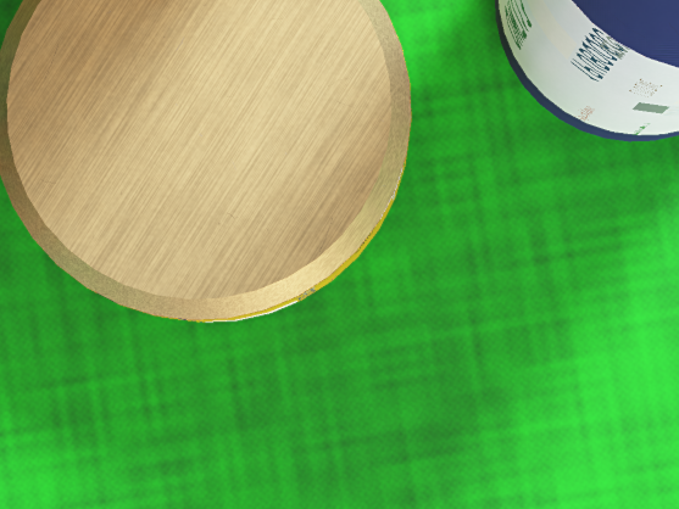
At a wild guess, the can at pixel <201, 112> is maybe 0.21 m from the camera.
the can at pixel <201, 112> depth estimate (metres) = 0.43
